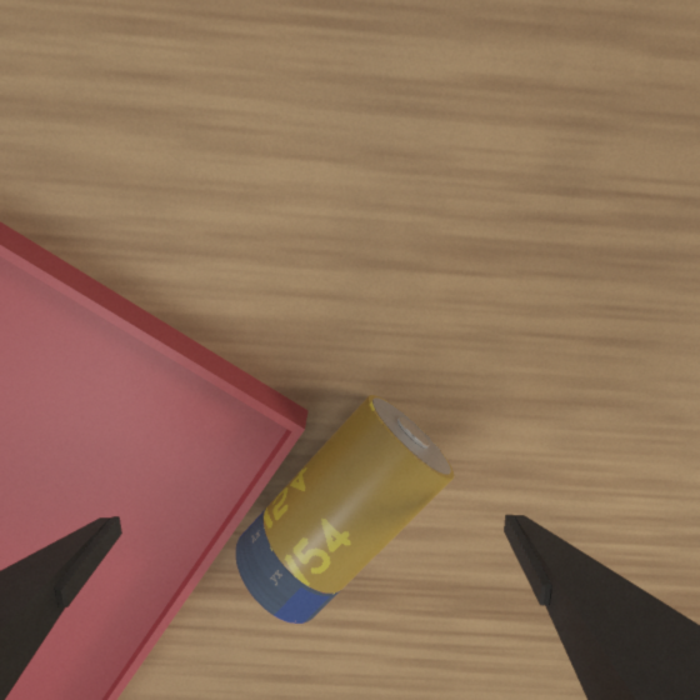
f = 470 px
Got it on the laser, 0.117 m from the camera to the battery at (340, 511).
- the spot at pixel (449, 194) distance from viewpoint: 0.128 m
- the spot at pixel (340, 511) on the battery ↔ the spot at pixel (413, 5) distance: 0.128 m
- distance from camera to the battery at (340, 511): 0.117 m
